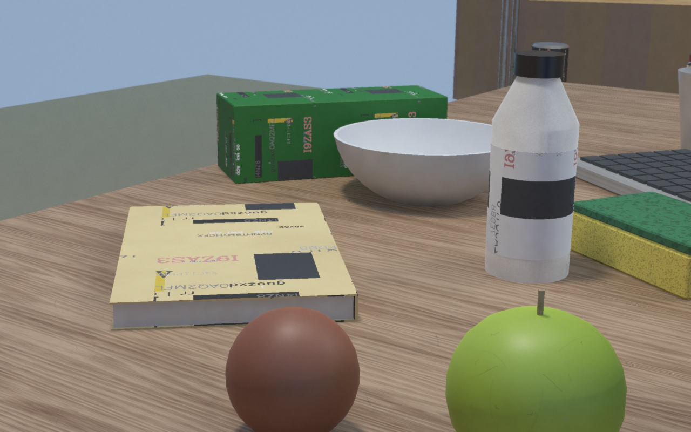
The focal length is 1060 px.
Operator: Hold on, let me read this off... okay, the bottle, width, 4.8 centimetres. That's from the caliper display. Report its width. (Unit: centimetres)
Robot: 4.8 centimetres
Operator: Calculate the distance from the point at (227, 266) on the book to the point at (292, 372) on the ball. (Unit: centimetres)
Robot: approximately 19.5 centimetres
